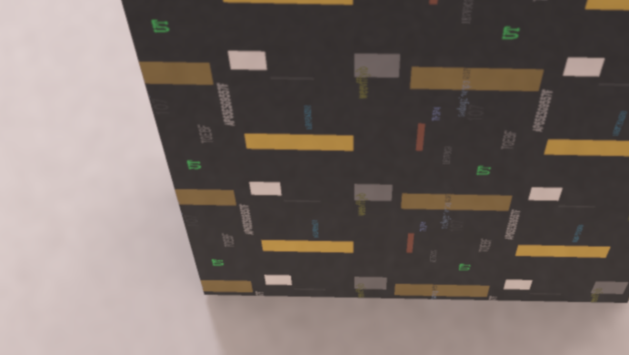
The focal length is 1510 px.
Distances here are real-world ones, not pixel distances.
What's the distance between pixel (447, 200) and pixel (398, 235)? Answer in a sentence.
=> The Euclidean distance from pixel (447, 200) to pixel (398, 235) measures 2.1 centimetres.
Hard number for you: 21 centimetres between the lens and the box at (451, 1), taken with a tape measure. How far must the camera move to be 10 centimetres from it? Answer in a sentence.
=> That comes to 11 centimetres.
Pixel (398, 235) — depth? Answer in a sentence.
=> The z-distance from the camera to pixel (398, 235) is 29.6 centimetres.
